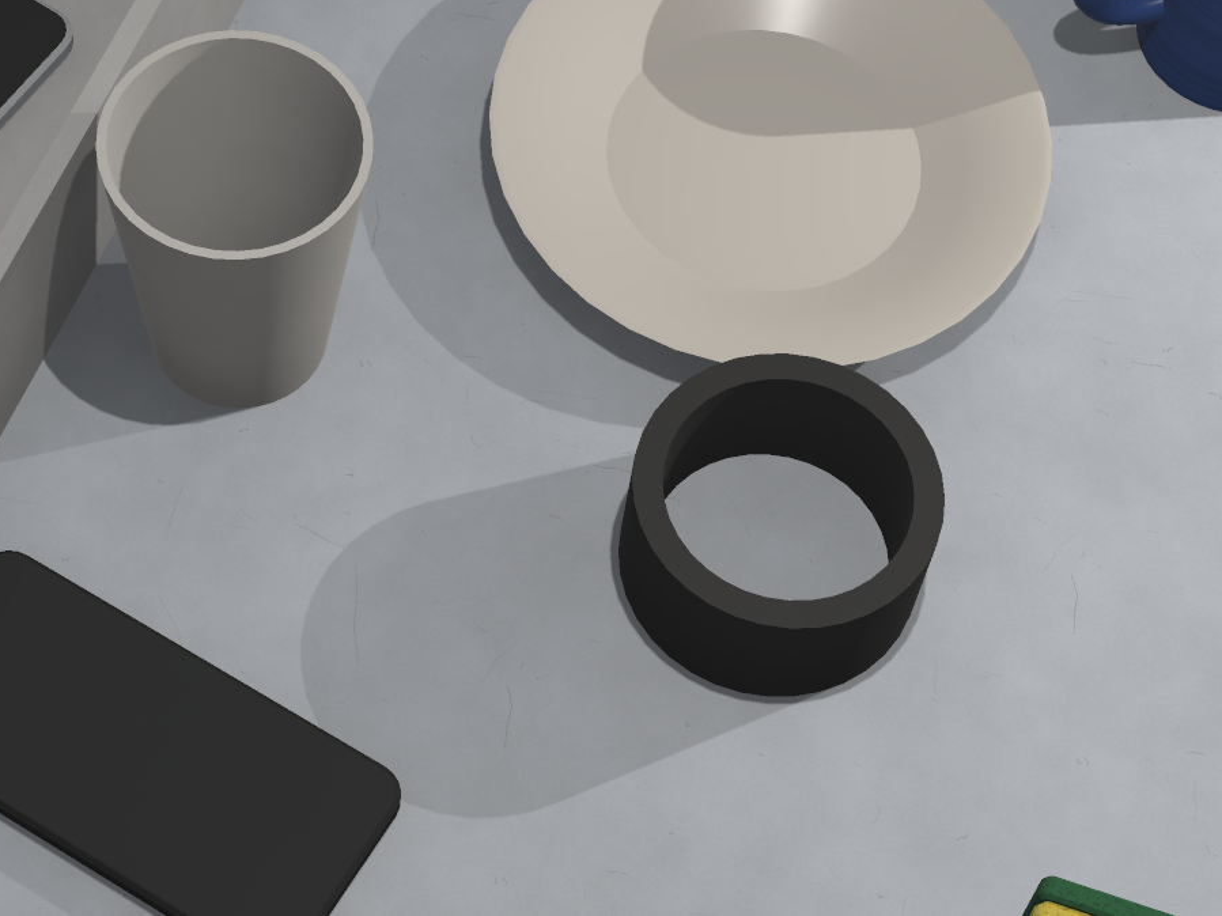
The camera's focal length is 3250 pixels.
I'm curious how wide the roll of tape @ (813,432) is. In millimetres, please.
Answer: about 92 millimeters
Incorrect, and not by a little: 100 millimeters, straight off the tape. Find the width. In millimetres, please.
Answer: 100 millimeters
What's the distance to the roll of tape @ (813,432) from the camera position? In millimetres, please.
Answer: about 1111 millimeters
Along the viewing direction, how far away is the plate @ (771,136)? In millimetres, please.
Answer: about 1193 millimeters
